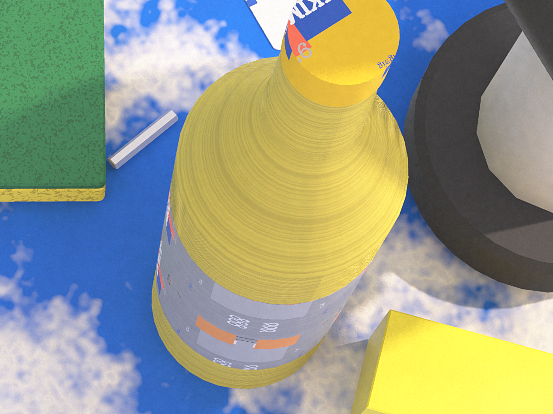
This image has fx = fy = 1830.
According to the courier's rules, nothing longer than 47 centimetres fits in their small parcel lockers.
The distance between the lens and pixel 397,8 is 81.7 centimetres.
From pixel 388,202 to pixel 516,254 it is 18.5 centimetres.
